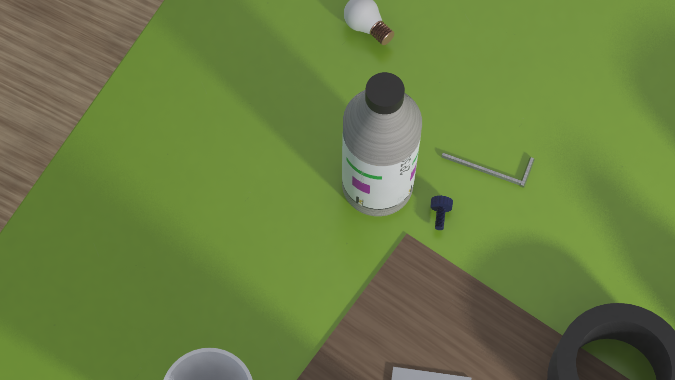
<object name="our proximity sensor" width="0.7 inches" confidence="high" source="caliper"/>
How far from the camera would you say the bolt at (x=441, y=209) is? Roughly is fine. 42 inches
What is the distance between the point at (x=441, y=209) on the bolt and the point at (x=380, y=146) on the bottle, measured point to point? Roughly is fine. 5 inches
